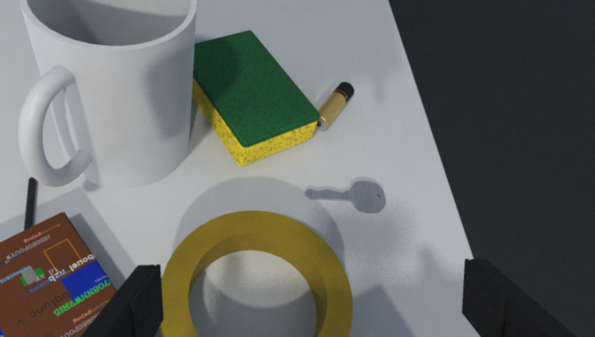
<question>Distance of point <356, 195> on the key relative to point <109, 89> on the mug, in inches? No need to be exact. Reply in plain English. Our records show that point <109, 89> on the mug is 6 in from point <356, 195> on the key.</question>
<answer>You said it's 6 in.</answer>
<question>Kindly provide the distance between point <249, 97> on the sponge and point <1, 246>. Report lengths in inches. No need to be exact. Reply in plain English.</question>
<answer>6 in</answer>
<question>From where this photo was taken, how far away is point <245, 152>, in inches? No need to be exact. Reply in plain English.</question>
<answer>11 in.</answer>
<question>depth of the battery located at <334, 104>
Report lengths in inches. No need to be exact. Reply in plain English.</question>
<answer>12 in.</answer>
